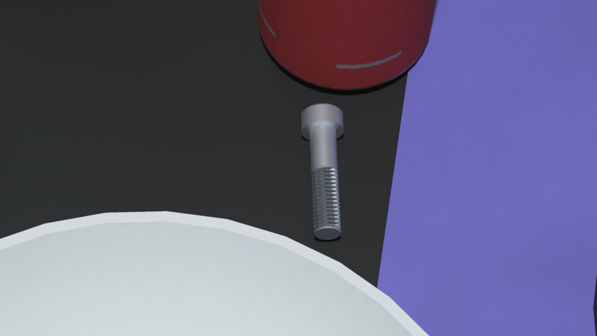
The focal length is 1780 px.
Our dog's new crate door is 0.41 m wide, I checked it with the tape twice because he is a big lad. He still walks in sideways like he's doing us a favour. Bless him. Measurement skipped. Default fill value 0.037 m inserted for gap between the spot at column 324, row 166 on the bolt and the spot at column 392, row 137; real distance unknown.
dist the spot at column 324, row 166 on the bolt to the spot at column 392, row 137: 0.028 m.
